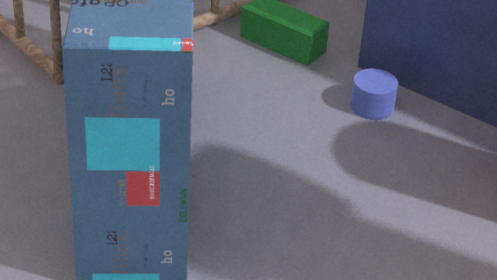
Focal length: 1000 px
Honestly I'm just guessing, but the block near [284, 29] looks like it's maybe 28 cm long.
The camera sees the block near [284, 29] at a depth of 75.4 cm.
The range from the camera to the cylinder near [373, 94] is 69.7 cm.
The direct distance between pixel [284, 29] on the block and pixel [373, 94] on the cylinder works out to 9.7 cm.
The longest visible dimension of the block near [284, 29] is 7 cm.
